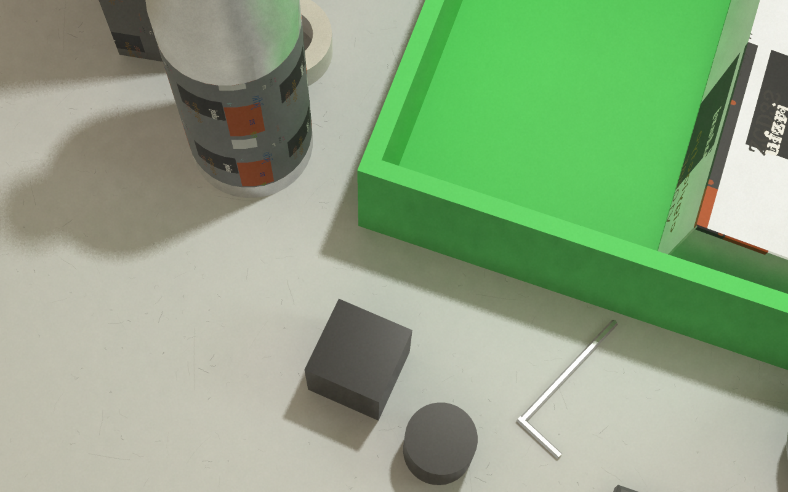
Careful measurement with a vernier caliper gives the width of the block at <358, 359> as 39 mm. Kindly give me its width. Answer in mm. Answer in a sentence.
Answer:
That's given as 39 mm.
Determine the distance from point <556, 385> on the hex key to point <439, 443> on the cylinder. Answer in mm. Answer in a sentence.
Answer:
It comes to 69 mm.
